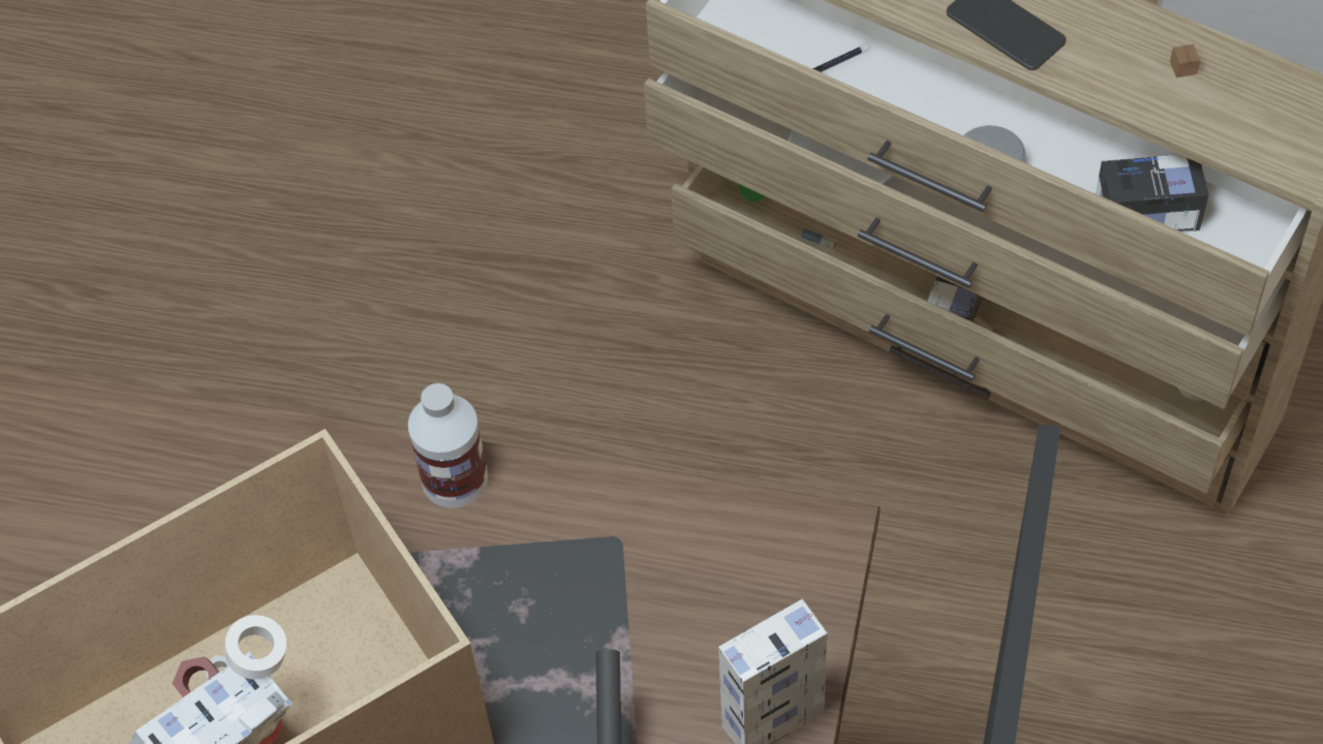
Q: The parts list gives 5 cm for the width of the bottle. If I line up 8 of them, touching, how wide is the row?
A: 40 cm
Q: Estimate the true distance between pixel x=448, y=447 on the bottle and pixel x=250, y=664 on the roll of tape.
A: 24 cm
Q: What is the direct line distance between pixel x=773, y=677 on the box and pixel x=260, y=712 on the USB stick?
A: 35 cm
